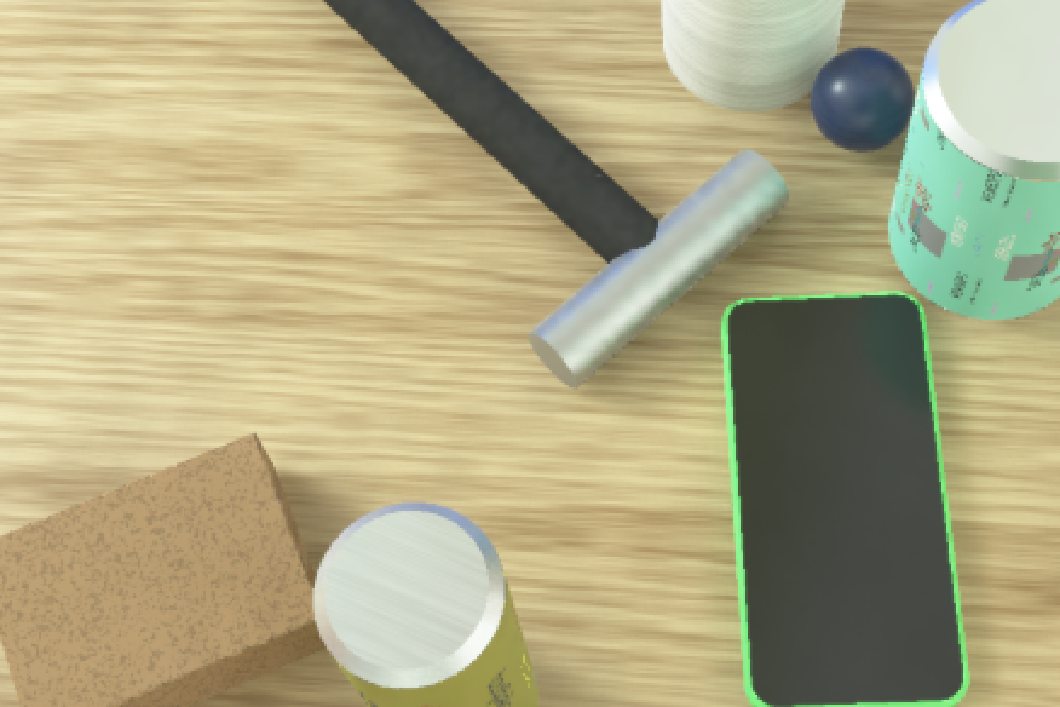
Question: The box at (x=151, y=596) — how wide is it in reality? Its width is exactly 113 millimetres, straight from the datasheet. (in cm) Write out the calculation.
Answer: Physical span = 11.3 cm (from the question)
Answer: 11.3 cm
